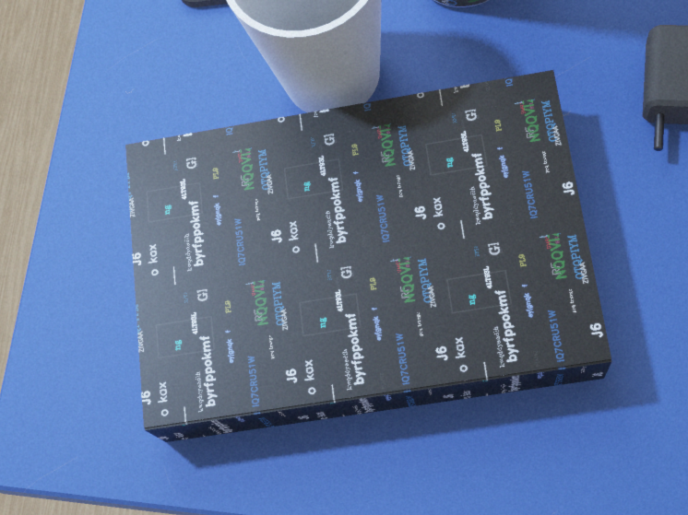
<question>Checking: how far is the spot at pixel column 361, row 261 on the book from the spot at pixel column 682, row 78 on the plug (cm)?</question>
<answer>17.5</answer>
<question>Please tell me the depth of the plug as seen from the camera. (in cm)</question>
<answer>48.8</answer>
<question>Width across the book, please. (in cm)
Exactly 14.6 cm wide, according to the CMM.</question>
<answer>14.6</answer>
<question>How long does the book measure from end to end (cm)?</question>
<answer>20.8</answer>
